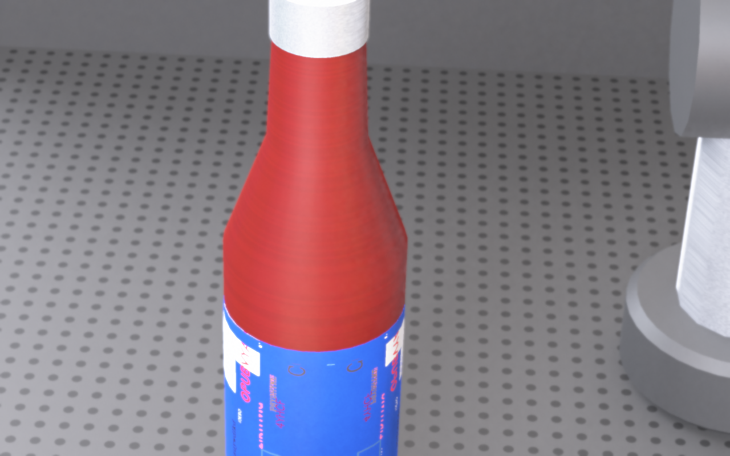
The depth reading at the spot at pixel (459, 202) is 89.6 centimeters.
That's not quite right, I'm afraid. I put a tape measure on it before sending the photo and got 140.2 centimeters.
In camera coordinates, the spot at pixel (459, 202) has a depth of 140.2 centimeters.
